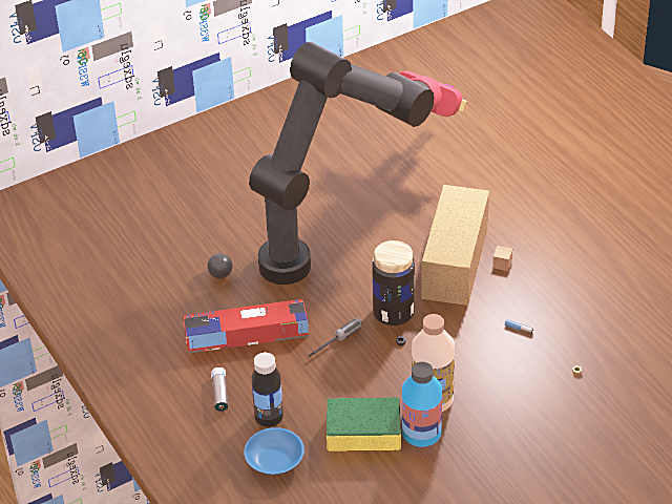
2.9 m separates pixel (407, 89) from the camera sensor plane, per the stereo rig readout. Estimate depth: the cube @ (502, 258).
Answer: About 3 m
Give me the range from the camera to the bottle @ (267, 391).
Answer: About 2.7 m
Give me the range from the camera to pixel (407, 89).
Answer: 2.9 m
